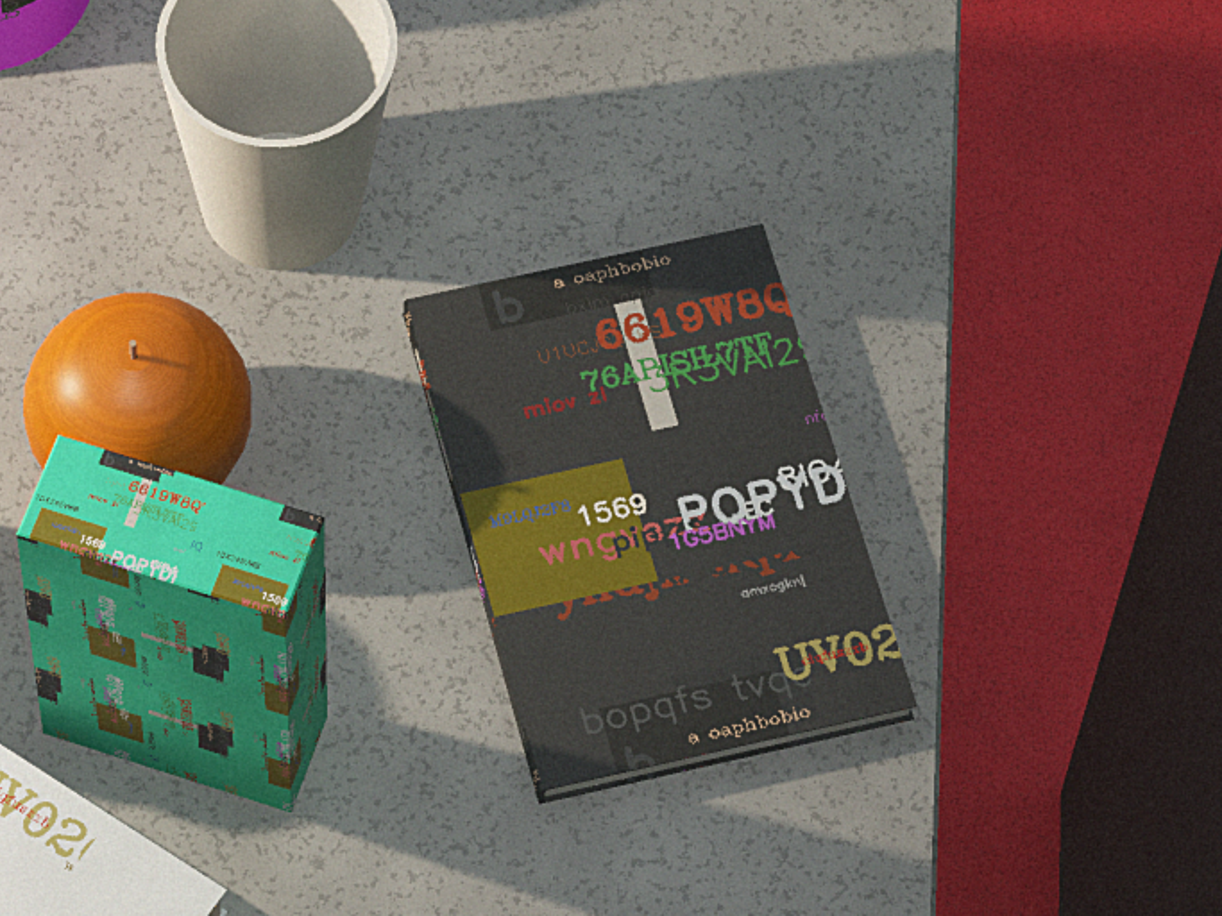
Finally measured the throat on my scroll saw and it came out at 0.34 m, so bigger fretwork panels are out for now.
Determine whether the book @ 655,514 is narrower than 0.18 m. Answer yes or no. yes
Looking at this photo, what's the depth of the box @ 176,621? It's 1.72 m away.
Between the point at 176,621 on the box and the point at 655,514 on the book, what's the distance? Somewhere around 0.23 m.
